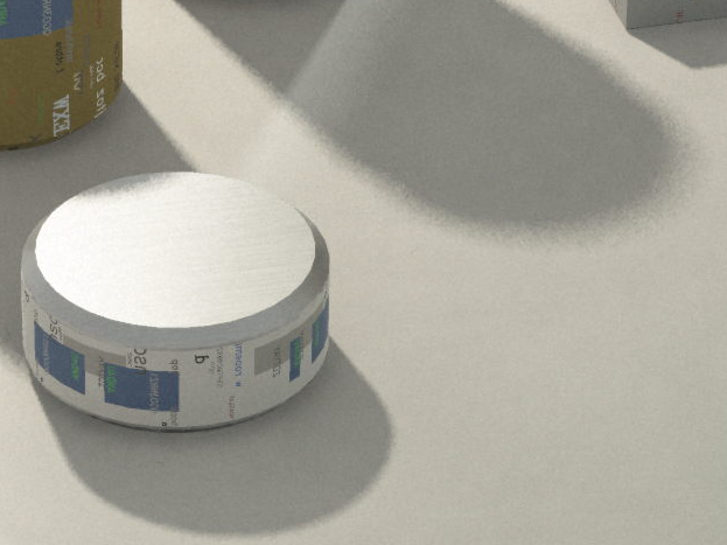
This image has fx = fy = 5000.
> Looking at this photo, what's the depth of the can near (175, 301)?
1.36 m
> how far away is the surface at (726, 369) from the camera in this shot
1.4 m
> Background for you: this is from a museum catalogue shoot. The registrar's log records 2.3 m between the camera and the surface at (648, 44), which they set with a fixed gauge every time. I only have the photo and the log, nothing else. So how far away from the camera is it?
2.3 m
